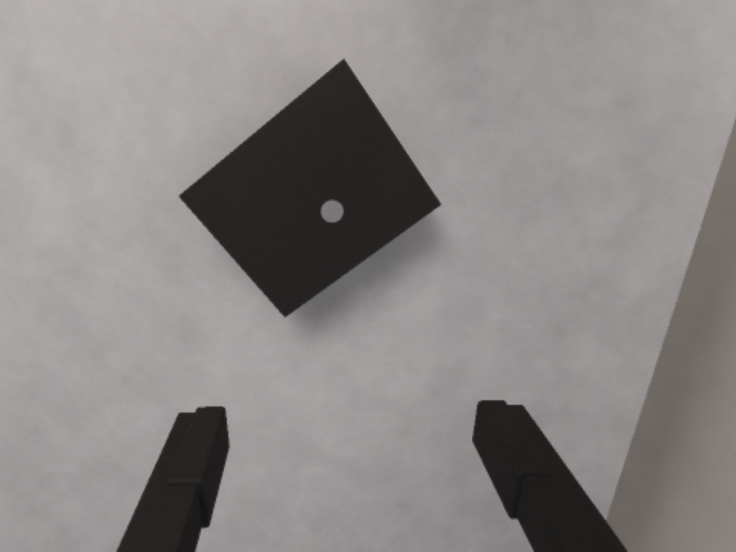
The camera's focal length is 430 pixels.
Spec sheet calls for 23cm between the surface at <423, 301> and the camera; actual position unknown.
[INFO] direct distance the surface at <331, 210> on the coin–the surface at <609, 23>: 33cm
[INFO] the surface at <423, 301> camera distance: 52cm
